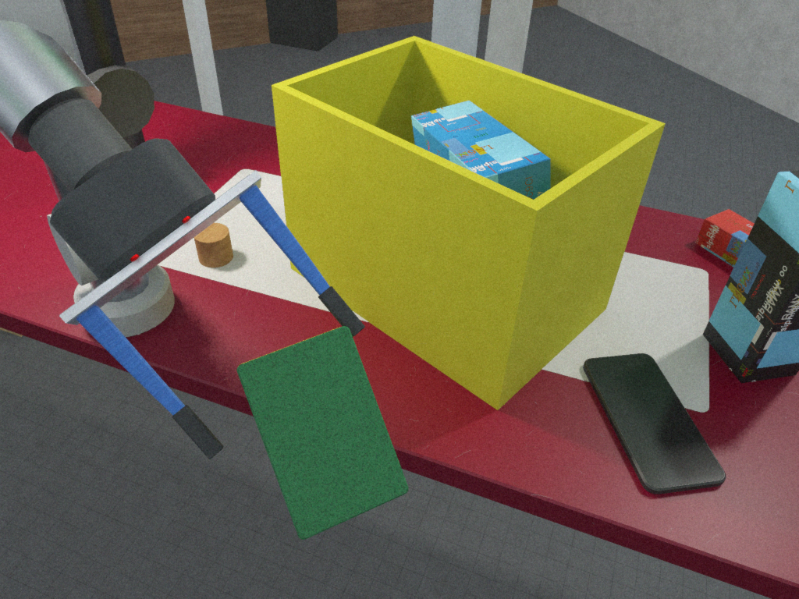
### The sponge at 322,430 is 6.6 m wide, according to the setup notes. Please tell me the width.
I think there's been a mix-up: it looks like 6.6 cm, not 6.6 m.

